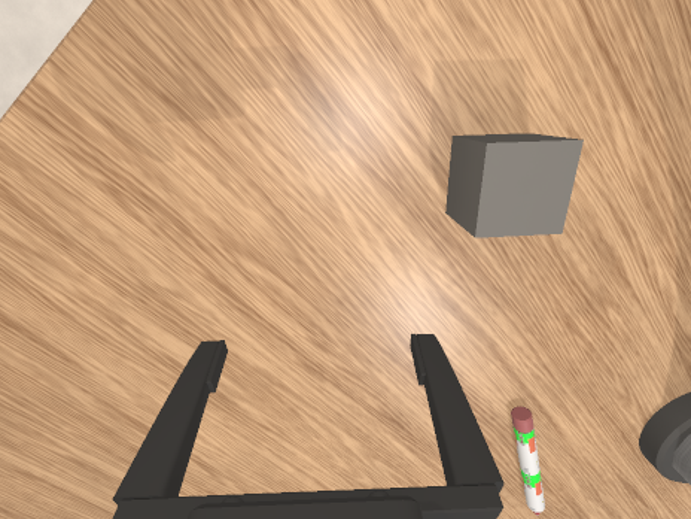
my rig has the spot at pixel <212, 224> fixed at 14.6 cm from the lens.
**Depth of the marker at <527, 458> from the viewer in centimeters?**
20.2 cm.

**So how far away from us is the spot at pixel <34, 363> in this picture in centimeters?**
16.7 cm.

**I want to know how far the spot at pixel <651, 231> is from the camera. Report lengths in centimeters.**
16 cm.

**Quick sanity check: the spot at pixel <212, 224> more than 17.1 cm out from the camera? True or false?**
False.

